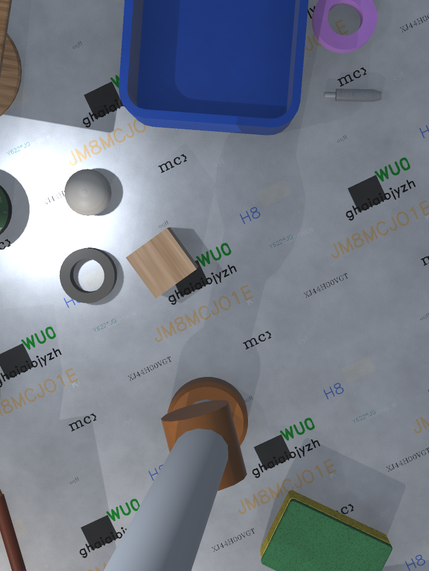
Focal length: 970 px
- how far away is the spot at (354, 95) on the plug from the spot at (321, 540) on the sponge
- Approx. 412 millimetres
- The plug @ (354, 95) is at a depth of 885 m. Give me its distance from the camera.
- That 885 m doesn't fit this picture. I'd estimate 885 millimetres.
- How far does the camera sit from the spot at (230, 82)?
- Approx. 895 millimetres
